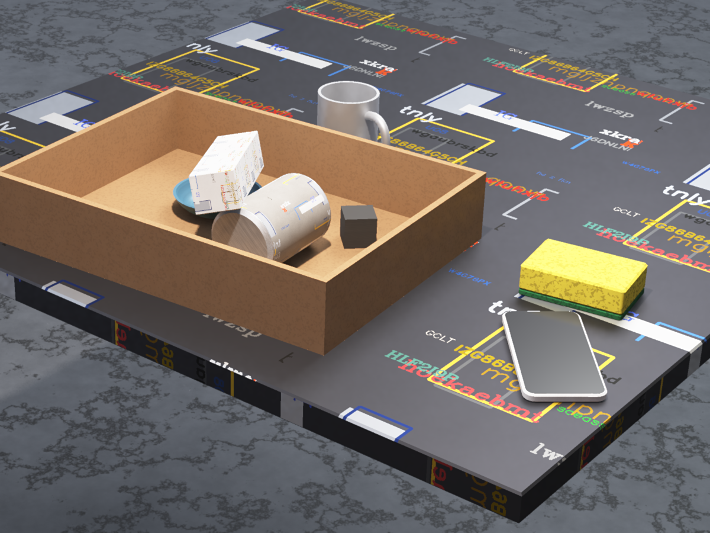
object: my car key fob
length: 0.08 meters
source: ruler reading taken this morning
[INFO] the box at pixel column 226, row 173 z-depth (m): 1.6
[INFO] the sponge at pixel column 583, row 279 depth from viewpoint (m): 1.6
